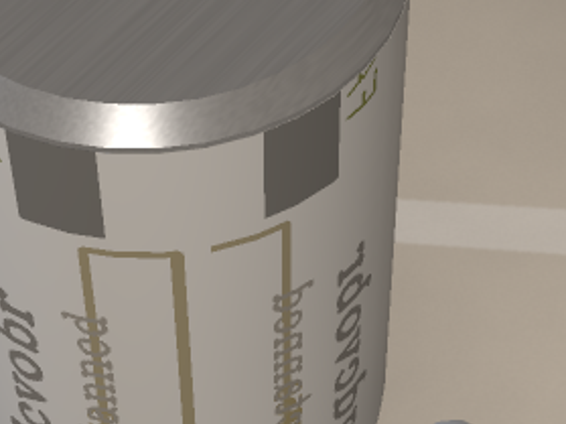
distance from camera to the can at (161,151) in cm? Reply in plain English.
Around 24.8 cm.

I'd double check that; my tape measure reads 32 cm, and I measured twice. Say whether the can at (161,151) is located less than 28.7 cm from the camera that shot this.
No

